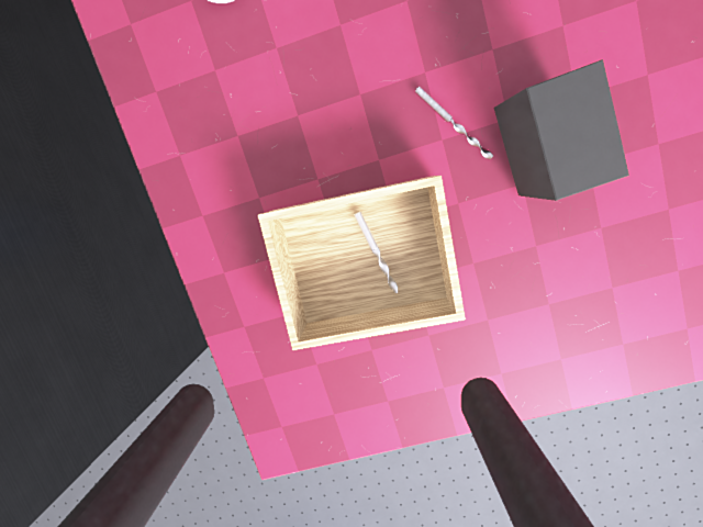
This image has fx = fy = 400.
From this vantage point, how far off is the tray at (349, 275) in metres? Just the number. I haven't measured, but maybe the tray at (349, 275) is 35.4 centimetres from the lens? 0.314
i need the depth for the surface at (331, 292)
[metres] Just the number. 0.317
